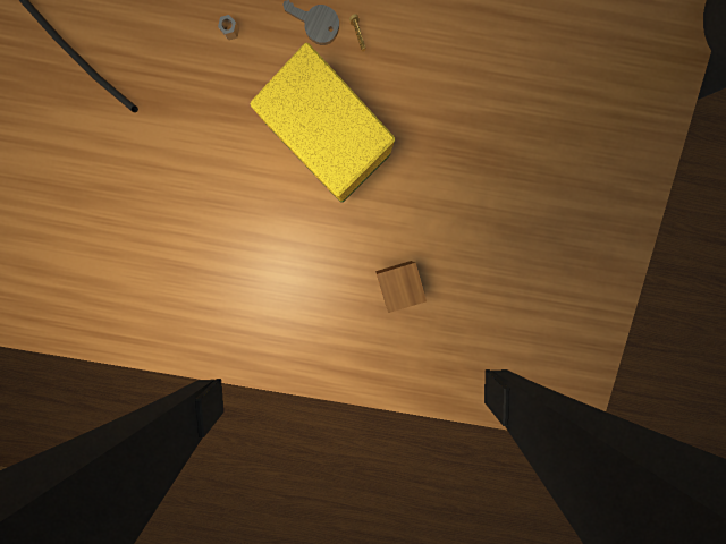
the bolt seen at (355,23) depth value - 21 cm
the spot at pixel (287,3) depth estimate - 21 cm
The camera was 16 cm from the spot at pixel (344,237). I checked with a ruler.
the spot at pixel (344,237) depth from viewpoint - 16 cm
